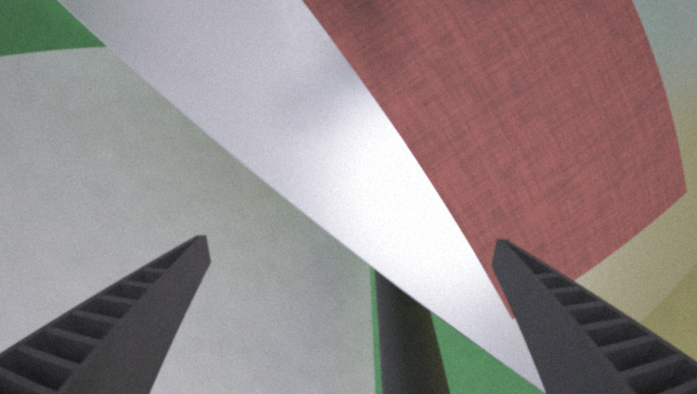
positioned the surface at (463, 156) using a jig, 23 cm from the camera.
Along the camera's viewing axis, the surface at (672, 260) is 26.2 cm out.
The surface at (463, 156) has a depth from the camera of 23 cm.
